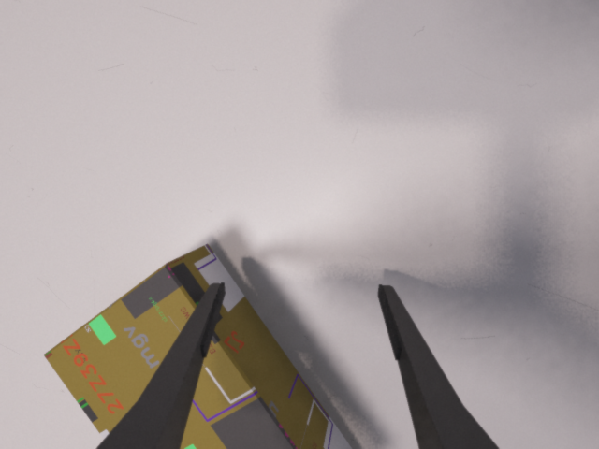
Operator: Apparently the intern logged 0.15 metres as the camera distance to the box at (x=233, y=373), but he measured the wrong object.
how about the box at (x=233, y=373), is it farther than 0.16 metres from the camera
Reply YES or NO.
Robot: NO
